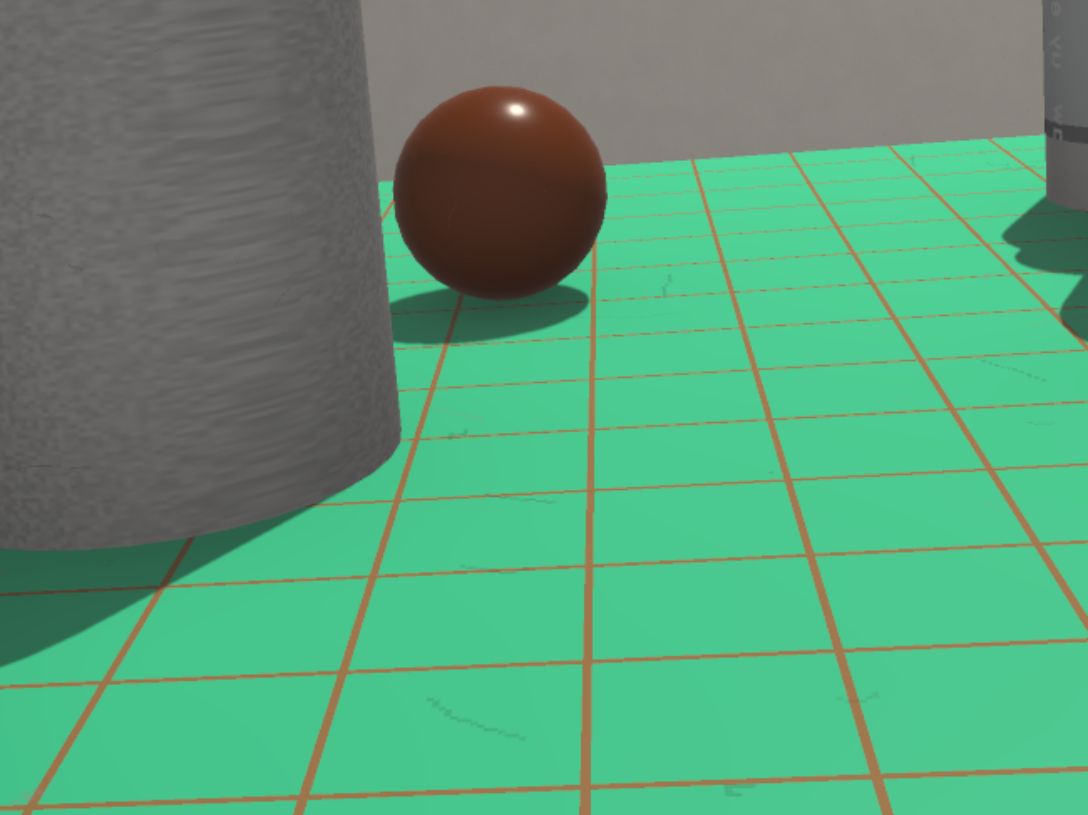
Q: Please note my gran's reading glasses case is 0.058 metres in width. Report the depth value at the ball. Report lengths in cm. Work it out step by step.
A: True span ≈ 4.1 cm
Endpoints: (394, 193), (606, 193)
Apparent span = 606 − 394 = 212 px
Focal length ≈ 1800 px
Depth = focal length × true span / apparent span = 1800 × 4.1 / 212 = 34.8 cm
